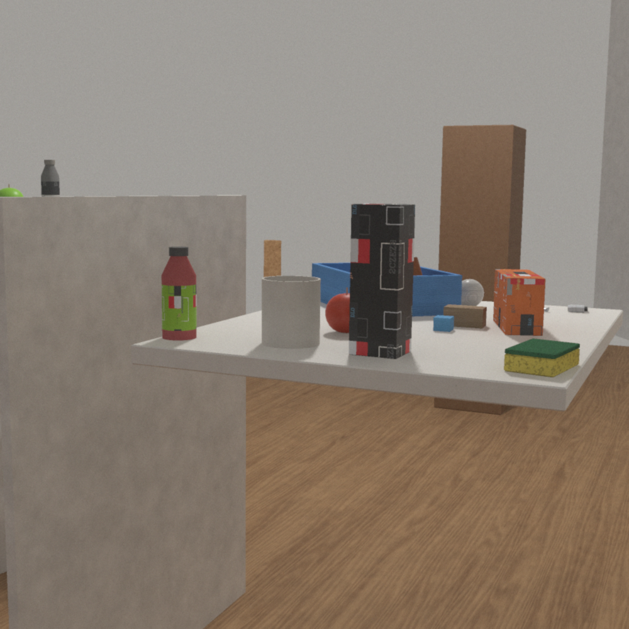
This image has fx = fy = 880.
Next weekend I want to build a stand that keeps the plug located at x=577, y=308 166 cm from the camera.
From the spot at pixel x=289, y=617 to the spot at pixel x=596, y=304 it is 496 cm.
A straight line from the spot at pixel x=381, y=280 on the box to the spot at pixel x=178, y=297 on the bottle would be 32 cm long.
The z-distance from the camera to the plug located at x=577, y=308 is 171 cm.
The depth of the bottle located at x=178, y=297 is 134 cm.
